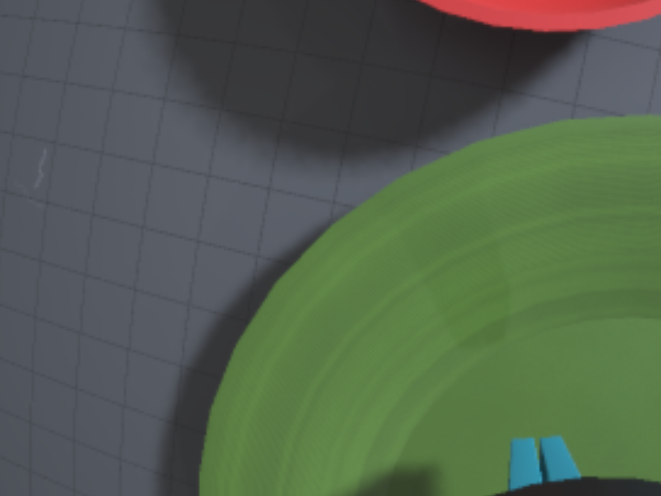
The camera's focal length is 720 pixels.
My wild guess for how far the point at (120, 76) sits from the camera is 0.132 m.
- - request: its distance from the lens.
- ~0.186 m
